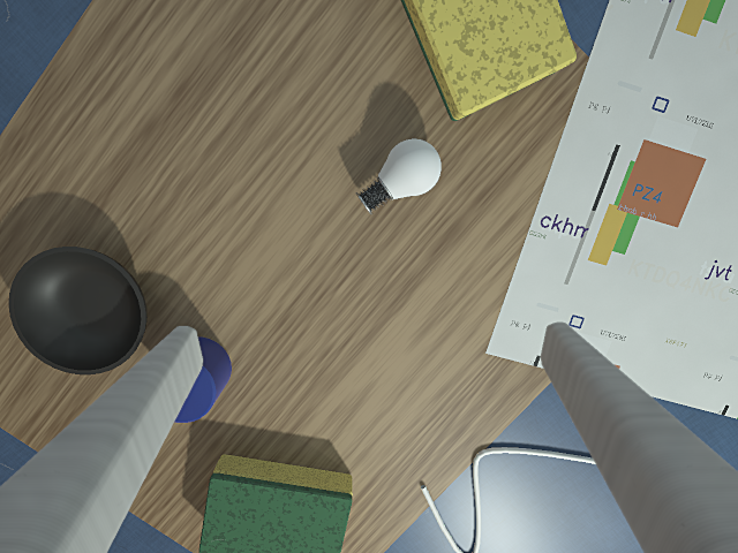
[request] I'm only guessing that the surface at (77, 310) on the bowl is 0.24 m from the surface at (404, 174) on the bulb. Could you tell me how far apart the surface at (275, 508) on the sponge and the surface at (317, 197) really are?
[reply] About 0.209 m, straight-line.
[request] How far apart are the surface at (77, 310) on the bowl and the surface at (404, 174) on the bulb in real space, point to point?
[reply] approx 0.228 m
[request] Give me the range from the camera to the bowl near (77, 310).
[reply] The camera is 0.291 m from the bowl near (77, 310).
